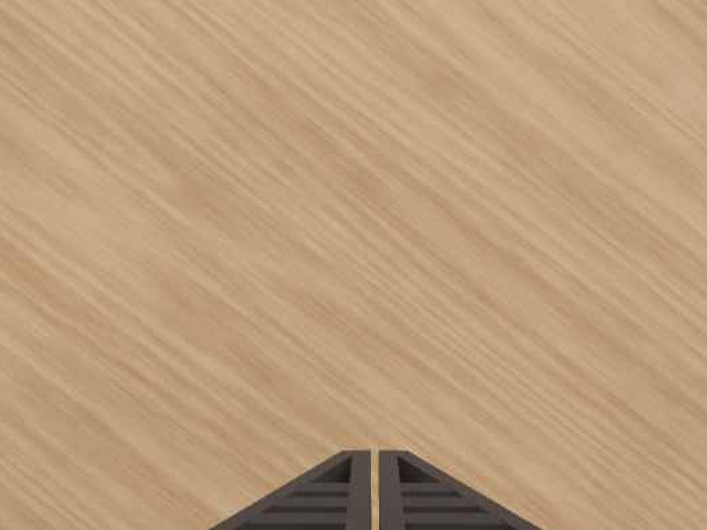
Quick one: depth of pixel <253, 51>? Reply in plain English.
It's roughly 18.1 cm from the lens.
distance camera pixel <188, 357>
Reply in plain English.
Estimated at 18.7 cm.
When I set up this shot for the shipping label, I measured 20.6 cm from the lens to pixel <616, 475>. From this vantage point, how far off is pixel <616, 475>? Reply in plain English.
Depth: 20.6 cm.
